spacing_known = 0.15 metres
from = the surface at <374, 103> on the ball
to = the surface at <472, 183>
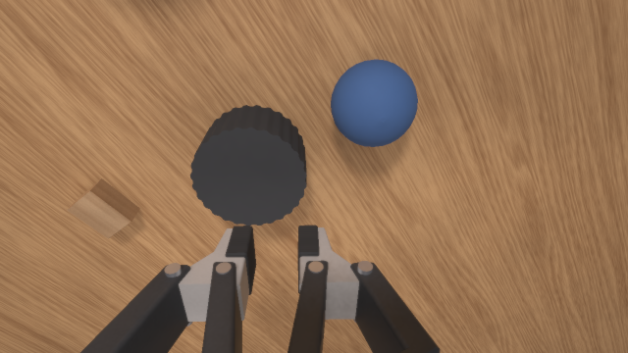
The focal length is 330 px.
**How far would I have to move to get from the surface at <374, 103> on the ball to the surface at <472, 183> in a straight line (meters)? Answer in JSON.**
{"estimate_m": 0.15}

